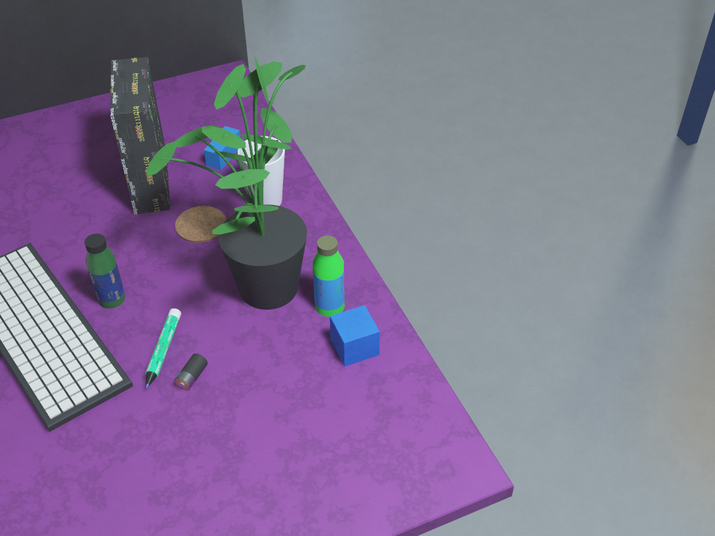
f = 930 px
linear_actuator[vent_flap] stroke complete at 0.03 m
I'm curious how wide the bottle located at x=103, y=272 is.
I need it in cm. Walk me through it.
Distance from the camera ≈ 139.9 cm
Edge pixels: (89, 274), (117, 266)
Span in pixels = √((117 − 89)² + (274 − 266)²) = 29 px
Physical span = distance from the camera × span in pixels / focal length = 139.9 × 29 / 930 = 4.4 cm
